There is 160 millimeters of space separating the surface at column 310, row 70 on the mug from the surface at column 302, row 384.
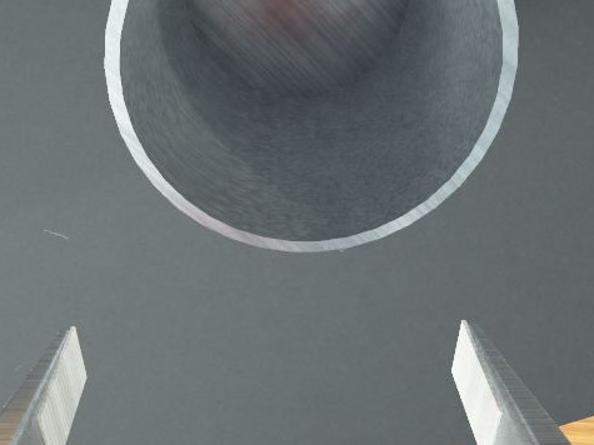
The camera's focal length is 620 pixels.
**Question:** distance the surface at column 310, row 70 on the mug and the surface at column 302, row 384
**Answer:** 160 millimeters

